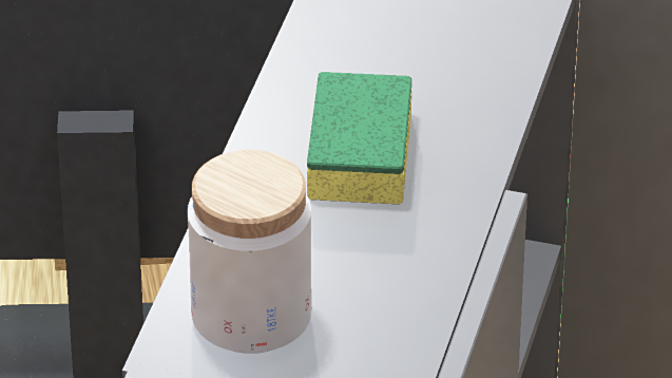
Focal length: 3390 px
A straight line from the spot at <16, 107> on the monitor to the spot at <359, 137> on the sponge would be 0.45 metres long.
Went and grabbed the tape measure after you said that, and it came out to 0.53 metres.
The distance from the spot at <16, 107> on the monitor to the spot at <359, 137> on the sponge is 0.53 metres.
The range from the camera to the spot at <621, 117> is 2.78 metres.
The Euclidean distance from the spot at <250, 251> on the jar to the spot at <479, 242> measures 0.23 metres.
